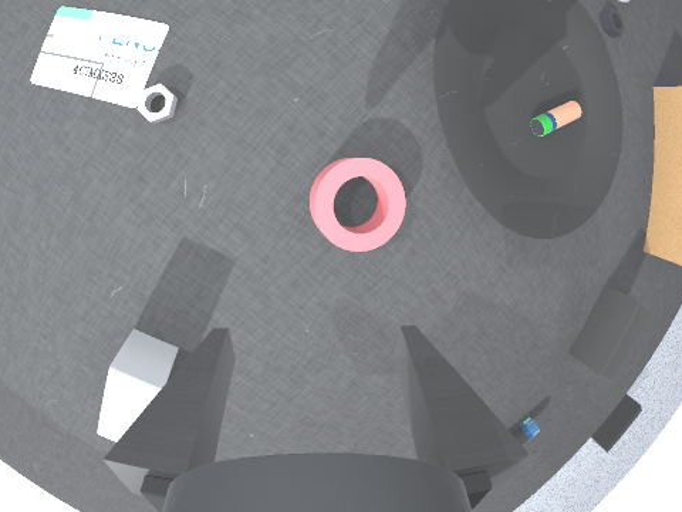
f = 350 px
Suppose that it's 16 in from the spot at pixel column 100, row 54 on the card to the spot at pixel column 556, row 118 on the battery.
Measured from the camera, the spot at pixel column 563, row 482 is 95 in away.
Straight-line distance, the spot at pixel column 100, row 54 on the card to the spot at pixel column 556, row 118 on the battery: 16 in.
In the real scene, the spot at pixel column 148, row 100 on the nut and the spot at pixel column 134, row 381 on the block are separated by 8.2 in, point to point.
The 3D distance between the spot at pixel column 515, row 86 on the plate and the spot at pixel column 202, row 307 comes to 13.8 in.
